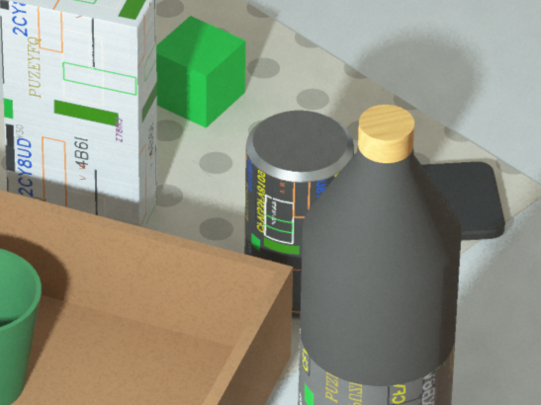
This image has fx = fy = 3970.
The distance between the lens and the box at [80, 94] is 2.5 metres.
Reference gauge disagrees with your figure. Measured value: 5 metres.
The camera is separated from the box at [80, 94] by 5 metres.
